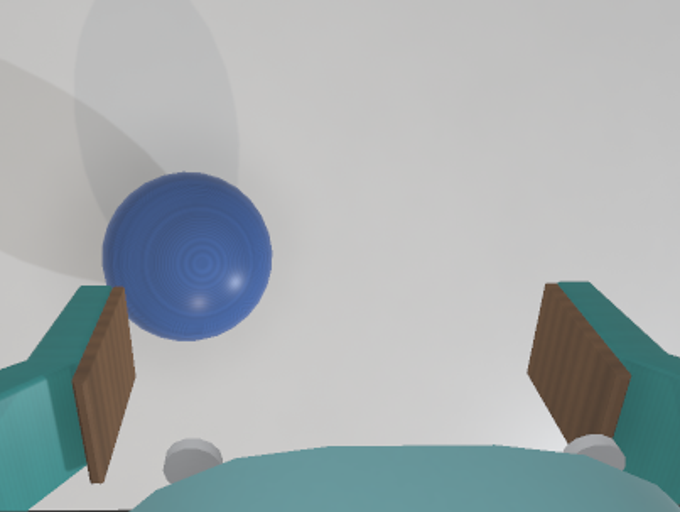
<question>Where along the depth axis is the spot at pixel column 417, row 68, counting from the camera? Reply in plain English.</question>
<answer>The spot at pixel column 417, row 68 sits about 0.317 metres away.</answer>
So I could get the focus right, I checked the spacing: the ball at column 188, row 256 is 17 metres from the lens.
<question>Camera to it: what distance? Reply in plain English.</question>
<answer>That 17 metres doesn't fit this picture. I'd estimate 0.216 metres.</answer>
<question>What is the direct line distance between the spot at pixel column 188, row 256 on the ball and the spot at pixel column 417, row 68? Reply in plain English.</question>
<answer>Estimated: 0.164 metres.</answer>
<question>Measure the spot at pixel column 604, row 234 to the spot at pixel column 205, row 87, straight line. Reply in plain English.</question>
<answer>Roughly 0.231 metres.</answer>
